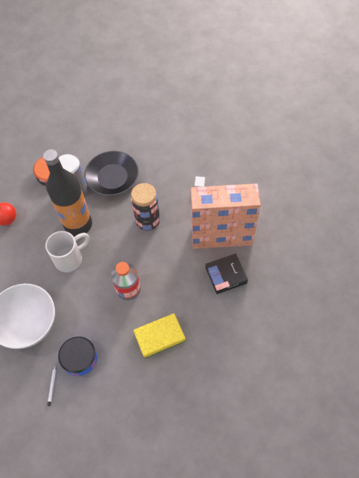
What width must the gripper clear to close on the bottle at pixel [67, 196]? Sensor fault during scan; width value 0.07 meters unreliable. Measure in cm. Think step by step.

Distance ≈ 123.4 cm
Edges: (50, 198), (79, 186)
Size in pixels = √((79 − 50)² + (198 − 186)²) = 31 px
Focal length ≈ 530 px
Real size = distance × size in pixels ÷ focal length = 123.4 × 31 ÷ 530 = 7.2 cm
